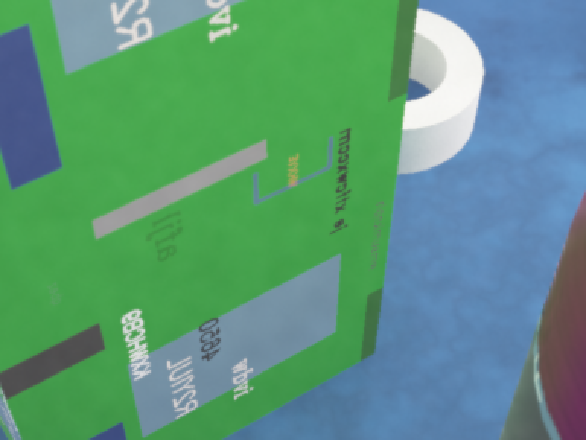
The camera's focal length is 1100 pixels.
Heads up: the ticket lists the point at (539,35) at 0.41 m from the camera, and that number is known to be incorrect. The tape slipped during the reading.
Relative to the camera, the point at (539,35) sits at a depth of 0.36 m.
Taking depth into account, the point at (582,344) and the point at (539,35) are 0.25 m apart.
